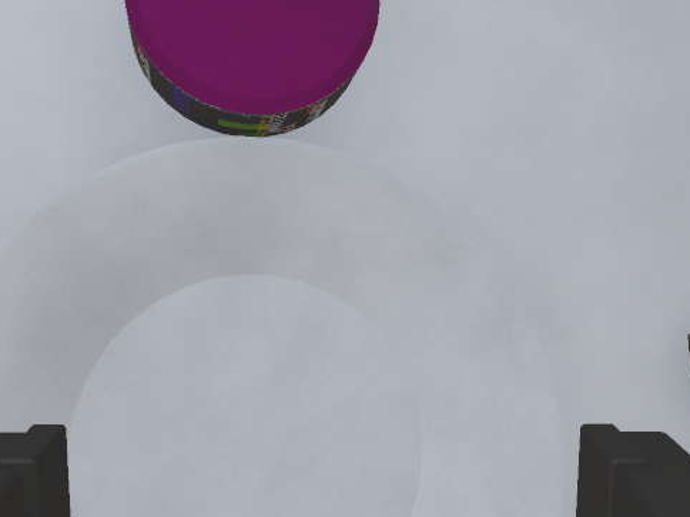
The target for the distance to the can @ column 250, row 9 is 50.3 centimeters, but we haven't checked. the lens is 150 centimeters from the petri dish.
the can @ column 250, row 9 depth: 24.6 centimeters
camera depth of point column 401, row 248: 26.8 centimeters
